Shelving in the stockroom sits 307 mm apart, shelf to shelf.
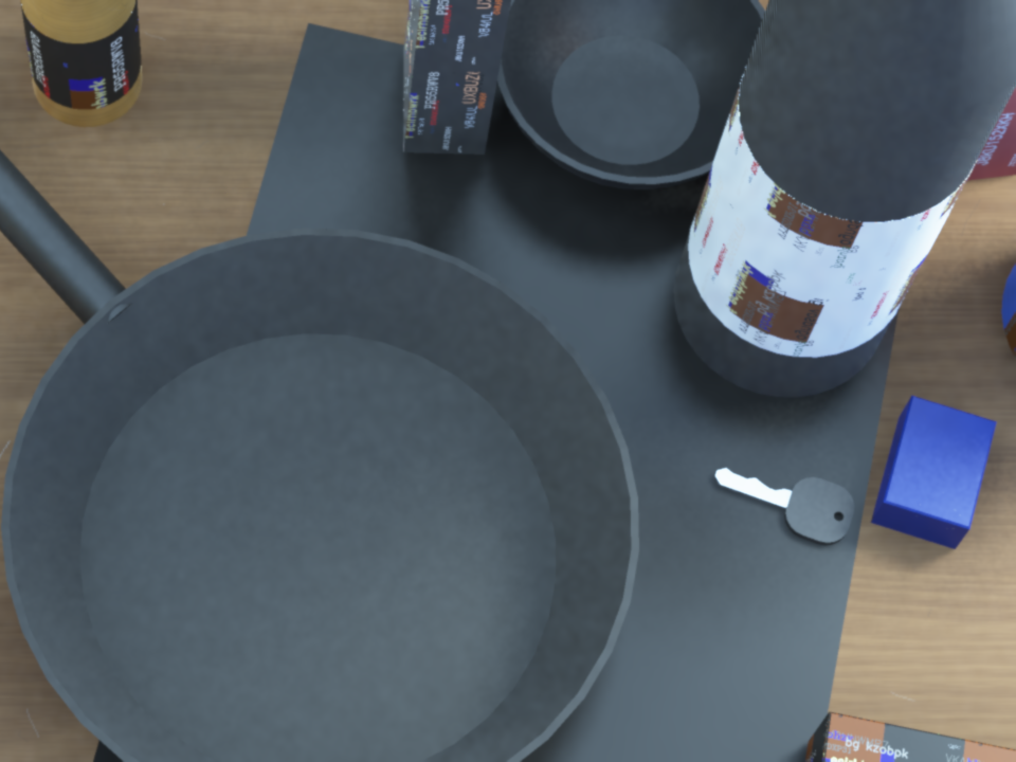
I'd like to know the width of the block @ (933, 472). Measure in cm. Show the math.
Distance ~ 103.3 cm
Edges: (887, 459), (980, 484)
Apparent size = sqrt((980 - 887)**2 + (484 - 459)**2) = 96 px
Focal length ~ 2650 px
Real size = distance * apparent size / focal length = 103.3 * 96 / 2650 = 3.7 cm
